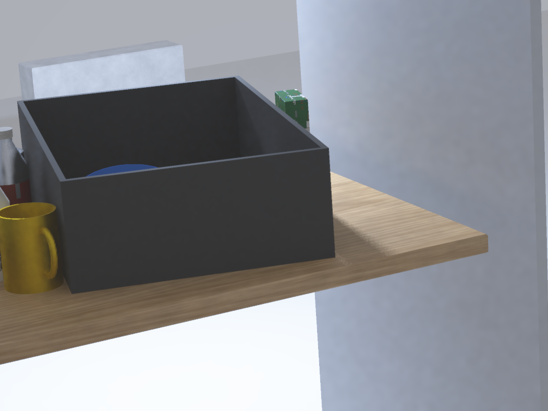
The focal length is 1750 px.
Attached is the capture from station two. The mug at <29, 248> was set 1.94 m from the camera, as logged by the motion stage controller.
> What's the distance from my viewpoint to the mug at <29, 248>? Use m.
1.94
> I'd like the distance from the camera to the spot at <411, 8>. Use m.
2.24
